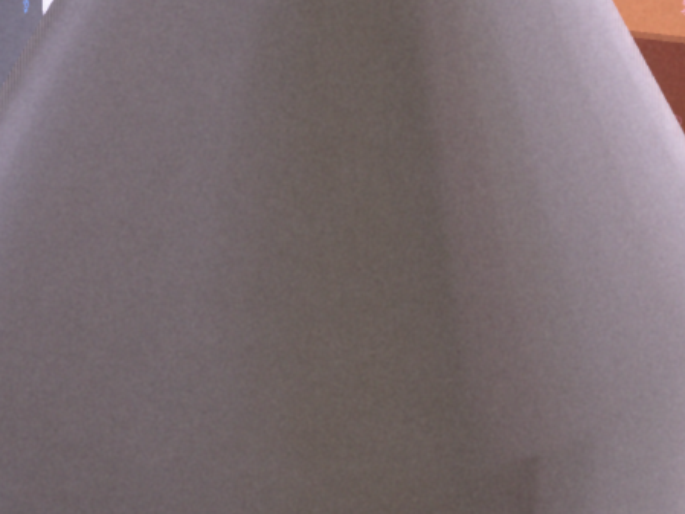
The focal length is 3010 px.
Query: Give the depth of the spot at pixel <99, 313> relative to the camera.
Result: That's 301 millimeters.
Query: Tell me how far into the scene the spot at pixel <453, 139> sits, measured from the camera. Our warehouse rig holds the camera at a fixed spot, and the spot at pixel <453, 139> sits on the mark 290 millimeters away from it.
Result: The depth is 290 millimeters.
